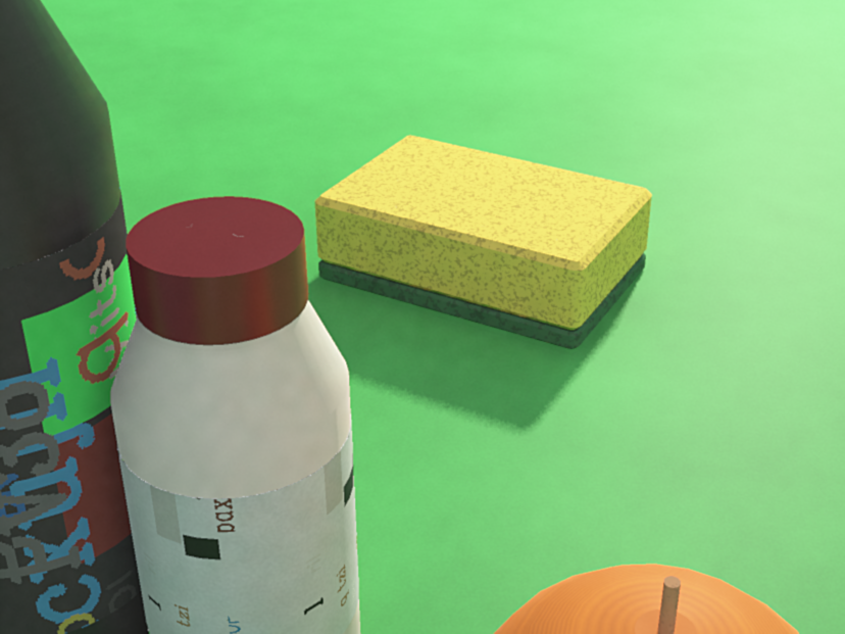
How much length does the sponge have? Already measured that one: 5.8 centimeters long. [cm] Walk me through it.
Real span = 5.8 cm, as given
So the length is 5.8 cm.
